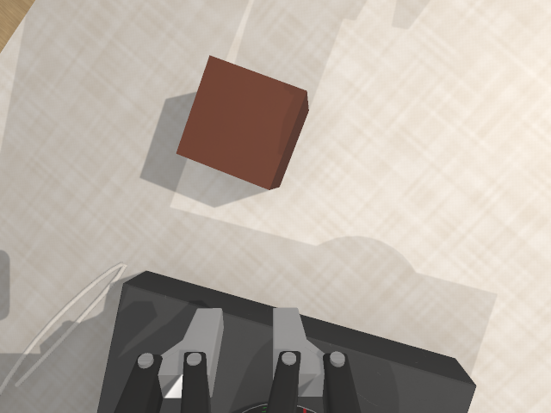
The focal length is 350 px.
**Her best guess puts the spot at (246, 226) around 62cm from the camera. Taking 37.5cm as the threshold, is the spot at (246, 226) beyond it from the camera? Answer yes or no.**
No

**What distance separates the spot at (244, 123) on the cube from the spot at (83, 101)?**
13.2cm

